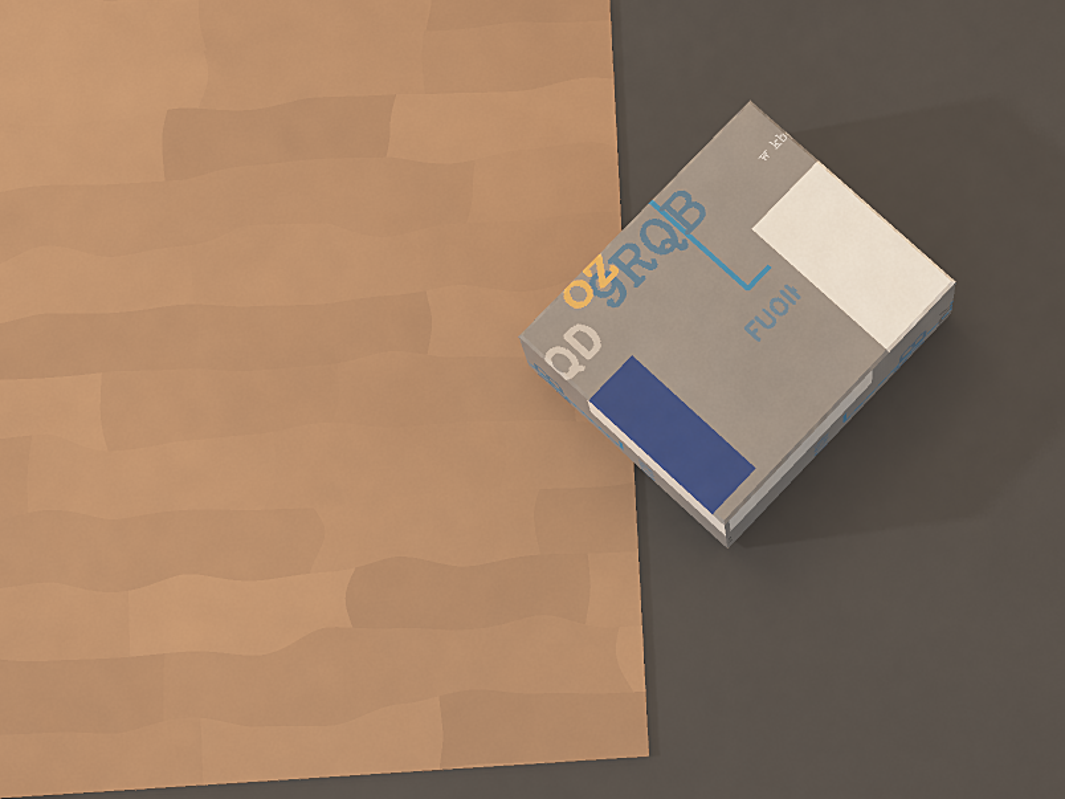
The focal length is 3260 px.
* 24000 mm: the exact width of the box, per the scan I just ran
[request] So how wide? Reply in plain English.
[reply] I think there's been a mix-up: it looks like 83 mm, not 24000 mm.
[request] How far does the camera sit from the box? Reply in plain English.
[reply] Close to 770 mm.
